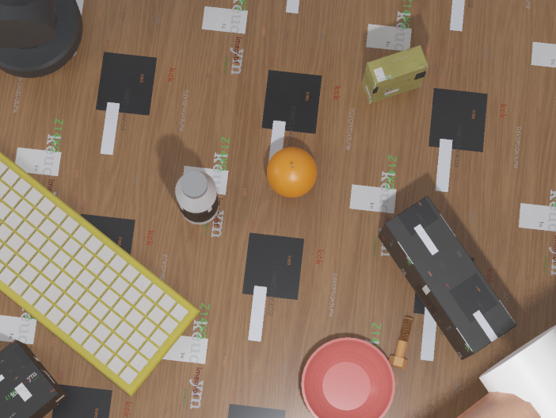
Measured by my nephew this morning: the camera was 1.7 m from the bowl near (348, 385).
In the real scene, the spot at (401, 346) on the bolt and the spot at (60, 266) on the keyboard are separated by 0.47 m, point to point.
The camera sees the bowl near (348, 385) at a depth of 1.7 m.
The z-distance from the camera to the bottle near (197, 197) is 1.61 m.
